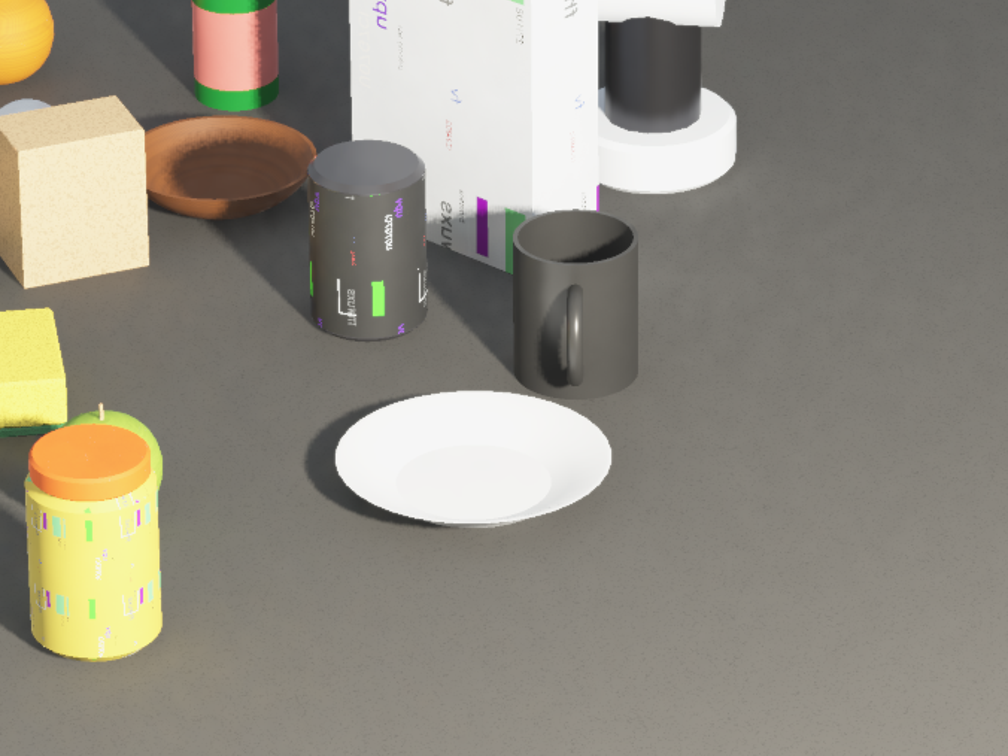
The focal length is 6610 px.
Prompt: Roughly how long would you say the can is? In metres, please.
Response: 0.13 meters

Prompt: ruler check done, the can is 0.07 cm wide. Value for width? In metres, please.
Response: 0.07 cm can't be right. It looks like about 0.07 meters.

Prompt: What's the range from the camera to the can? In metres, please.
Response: 4.14 meters

